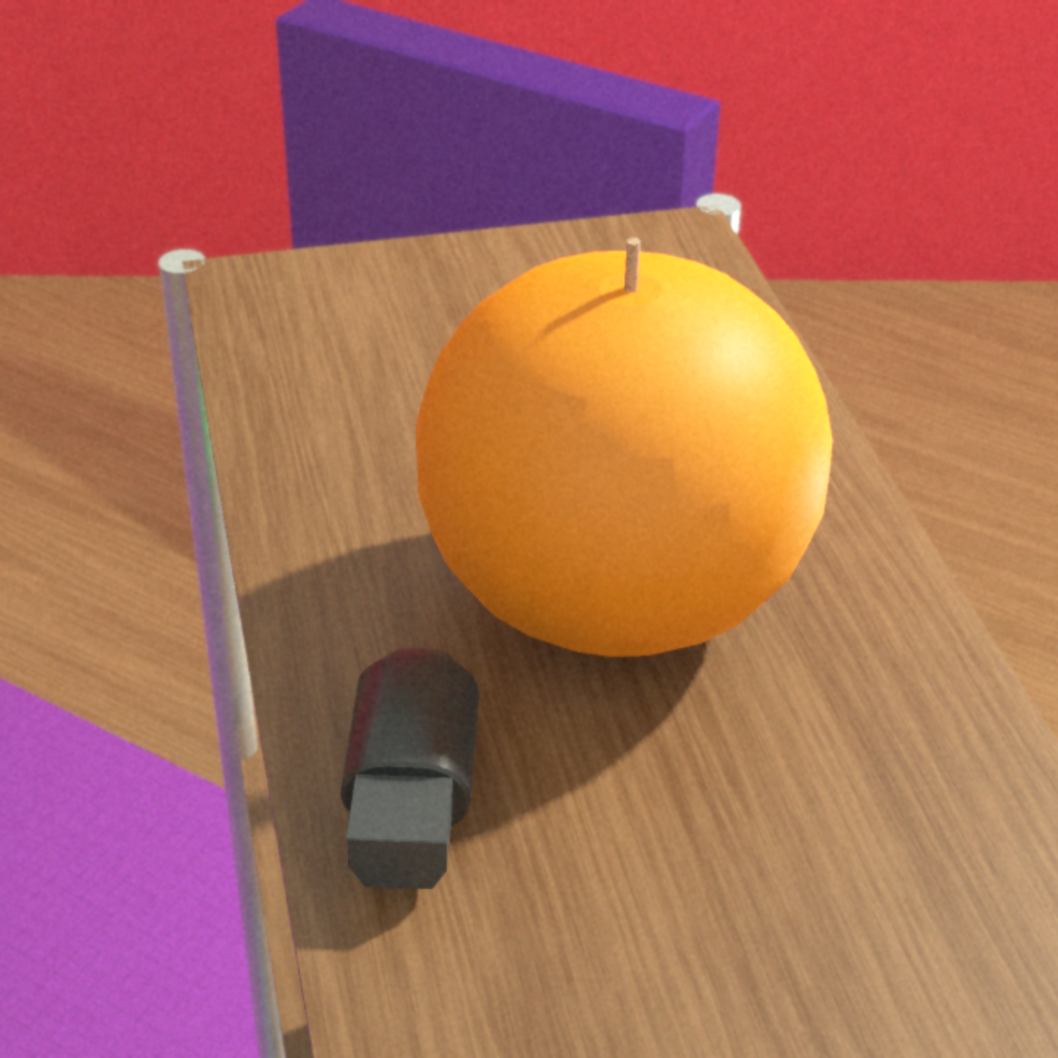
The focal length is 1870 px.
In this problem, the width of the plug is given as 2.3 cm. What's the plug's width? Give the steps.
True span ≈ 2.3 cm (your figure)
There's nothing to calculate: the width is 2.3 cm.
